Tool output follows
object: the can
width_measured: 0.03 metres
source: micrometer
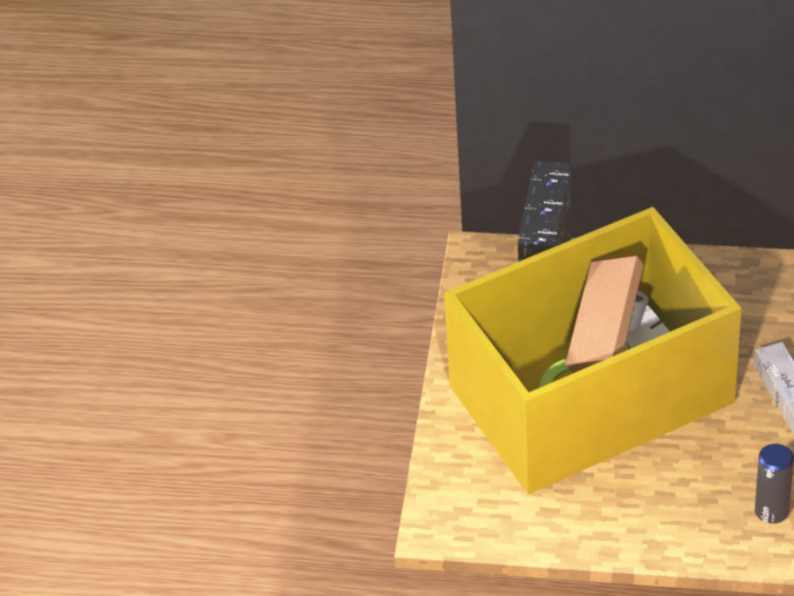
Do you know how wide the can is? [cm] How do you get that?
Real size = 3.0 cm (from the question)
No estimate is needed, so the answer is 3.0 cm.
